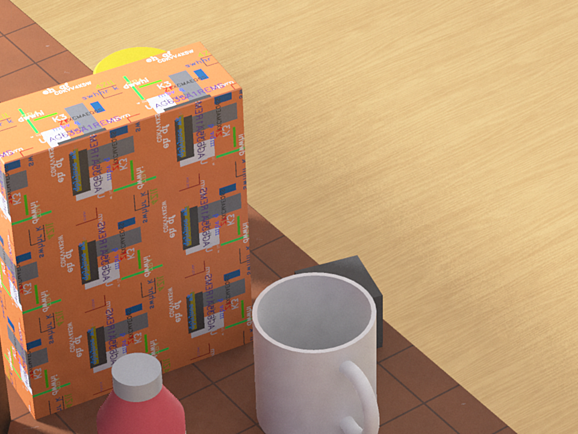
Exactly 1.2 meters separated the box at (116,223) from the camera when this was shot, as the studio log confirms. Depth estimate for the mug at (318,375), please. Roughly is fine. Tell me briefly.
Depth: 1.2 meters.
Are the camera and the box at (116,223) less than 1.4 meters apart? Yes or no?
Yes
